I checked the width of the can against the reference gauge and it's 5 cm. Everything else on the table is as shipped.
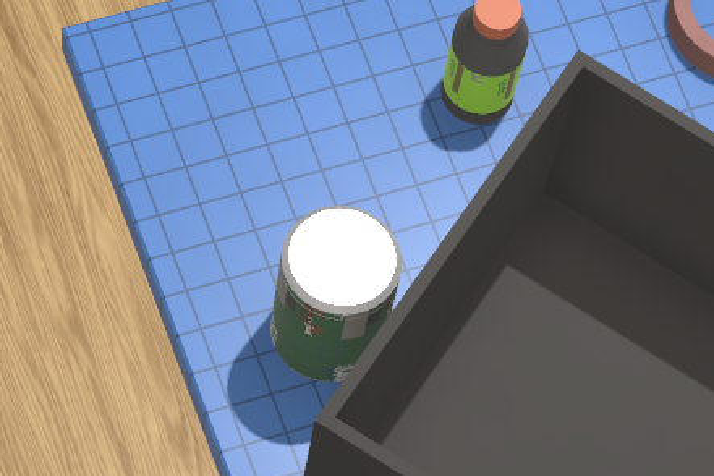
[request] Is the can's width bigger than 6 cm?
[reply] no
